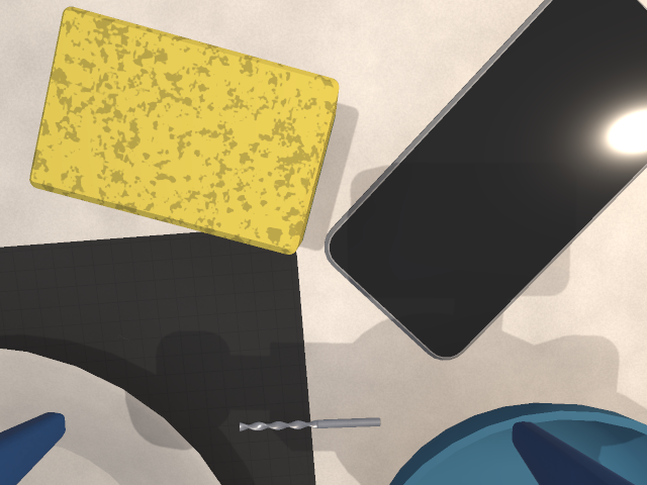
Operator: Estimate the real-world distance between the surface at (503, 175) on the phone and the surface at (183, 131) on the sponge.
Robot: 118 mm
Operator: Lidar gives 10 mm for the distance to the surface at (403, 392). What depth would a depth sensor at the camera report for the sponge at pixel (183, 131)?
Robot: 119 mm
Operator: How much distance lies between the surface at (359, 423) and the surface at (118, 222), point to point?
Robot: 132 mm
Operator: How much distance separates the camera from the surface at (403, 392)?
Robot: I think there's been a mix-up: it looks like 165 mm, not 10 mm.
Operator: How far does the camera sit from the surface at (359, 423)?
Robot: 163 mm
